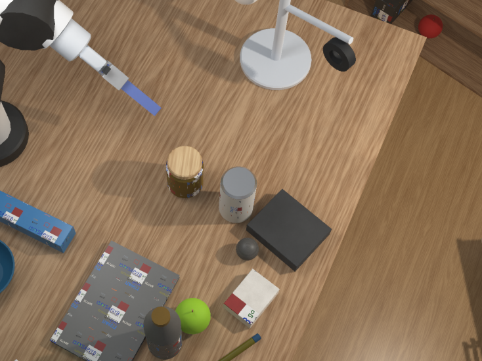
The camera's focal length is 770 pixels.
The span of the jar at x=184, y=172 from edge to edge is 7 centimetres.
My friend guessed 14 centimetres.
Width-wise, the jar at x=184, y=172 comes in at 7 centimetres.
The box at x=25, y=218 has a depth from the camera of 145 centimetres.
